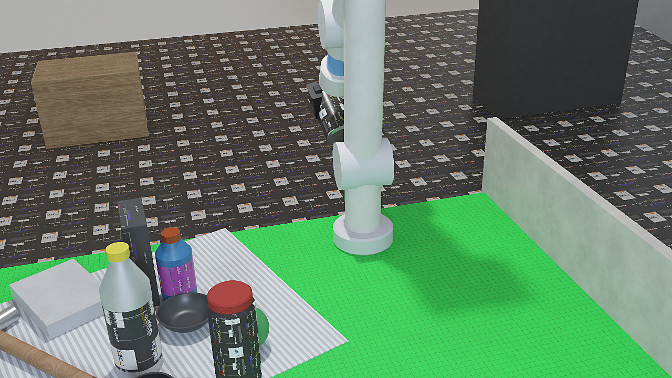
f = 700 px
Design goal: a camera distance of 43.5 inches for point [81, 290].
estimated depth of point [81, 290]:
45.5 inches.
